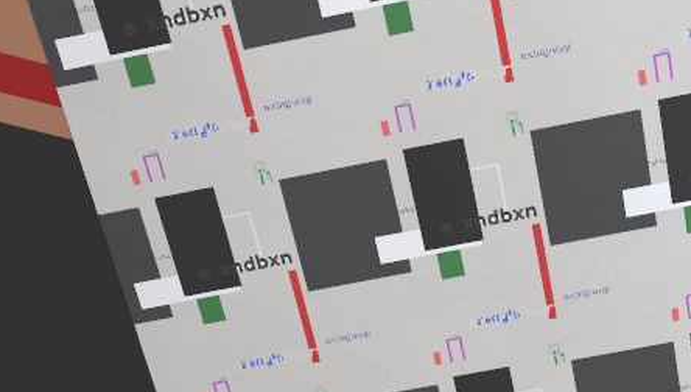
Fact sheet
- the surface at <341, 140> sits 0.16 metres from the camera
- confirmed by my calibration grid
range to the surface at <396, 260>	0.165 metres
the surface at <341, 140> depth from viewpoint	0.16 metres
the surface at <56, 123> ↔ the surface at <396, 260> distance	0.057 metres
